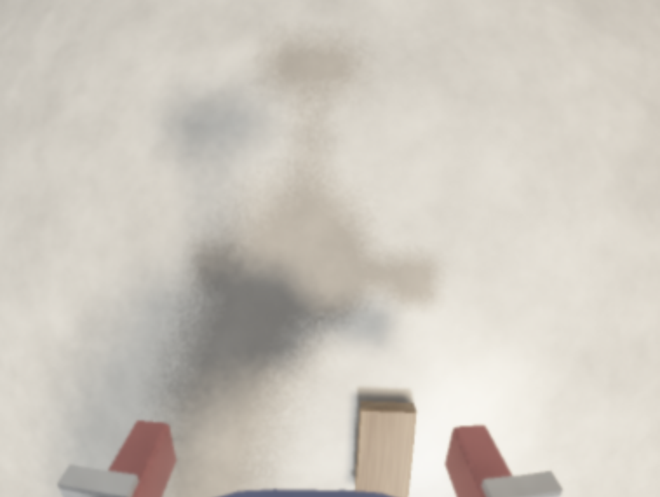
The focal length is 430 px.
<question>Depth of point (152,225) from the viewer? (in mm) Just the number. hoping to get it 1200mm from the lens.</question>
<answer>291</answer>
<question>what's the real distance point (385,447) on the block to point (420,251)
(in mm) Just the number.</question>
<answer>123</answer>
